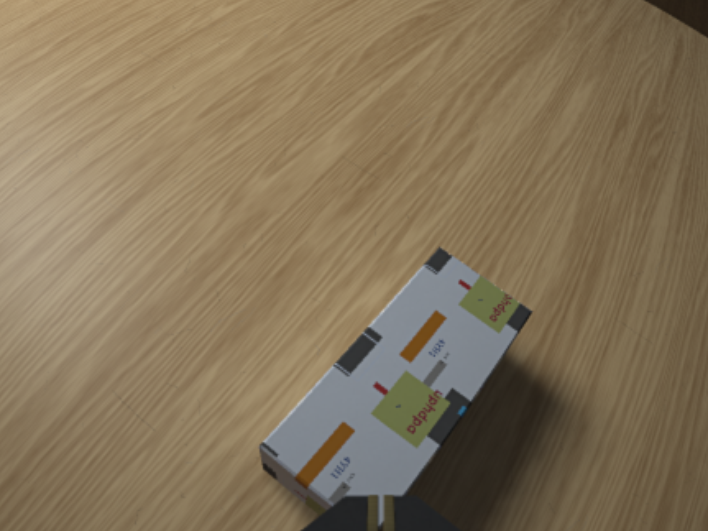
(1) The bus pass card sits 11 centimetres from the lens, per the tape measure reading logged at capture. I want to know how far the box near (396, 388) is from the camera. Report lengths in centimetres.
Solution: 16.2
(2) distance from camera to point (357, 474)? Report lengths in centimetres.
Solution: 14.5
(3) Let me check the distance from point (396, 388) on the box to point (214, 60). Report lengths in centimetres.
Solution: 23.1
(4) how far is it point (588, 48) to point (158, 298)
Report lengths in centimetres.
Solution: 36
